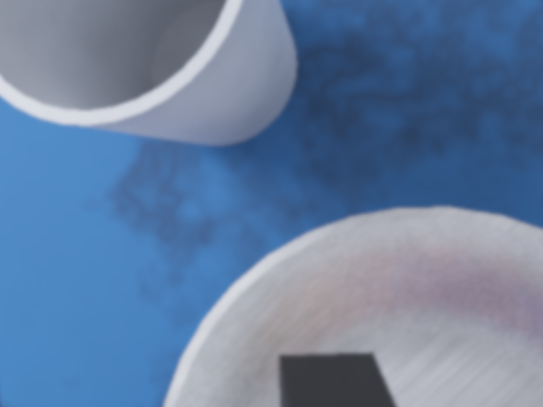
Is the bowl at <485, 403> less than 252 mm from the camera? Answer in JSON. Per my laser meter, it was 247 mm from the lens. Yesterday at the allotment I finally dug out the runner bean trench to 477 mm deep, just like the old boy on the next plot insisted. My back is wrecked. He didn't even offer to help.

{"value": true}

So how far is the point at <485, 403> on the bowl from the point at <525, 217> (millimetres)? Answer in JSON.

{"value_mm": 52}

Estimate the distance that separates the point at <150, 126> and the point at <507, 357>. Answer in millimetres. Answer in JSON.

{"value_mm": 118}

